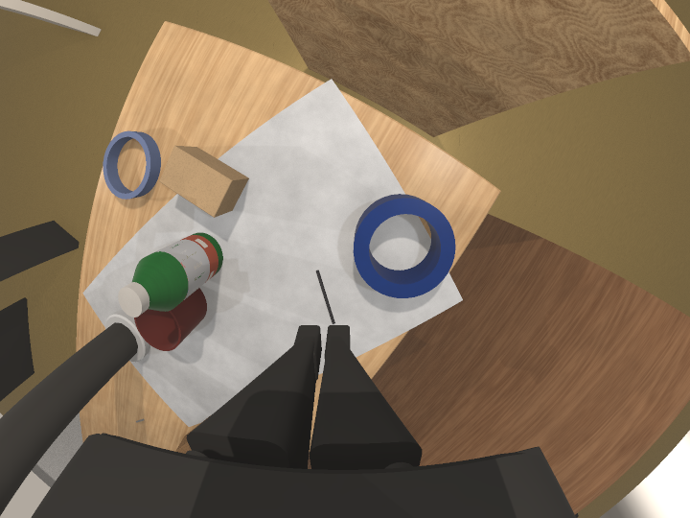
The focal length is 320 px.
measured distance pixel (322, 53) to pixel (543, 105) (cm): 89.4
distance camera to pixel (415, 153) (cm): 34.1
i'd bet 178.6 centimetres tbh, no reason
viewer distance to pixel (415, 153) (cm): 34.1
